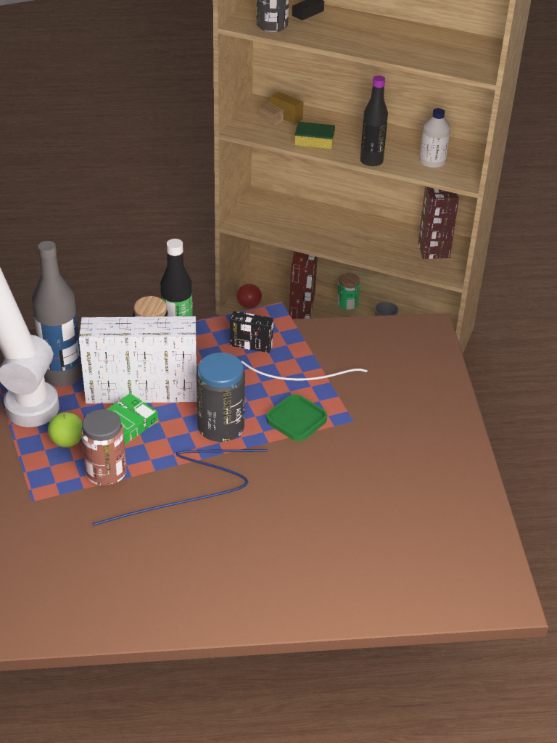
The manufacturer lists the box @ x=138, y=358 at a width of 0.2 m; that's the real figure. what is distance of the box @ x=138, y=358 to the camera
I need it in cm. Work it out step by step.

Physical size ≈ 20.0 cm (given)
Edges: (81, 360), (196, 359)
Size in the image = √((196 - 81)² + (360 - 359)²) = 115 px
Focal length ≈ 1220 px
Depth = focal length · physical size / size in the image = 1220 · 20.0 / 115 = 212.2 cm
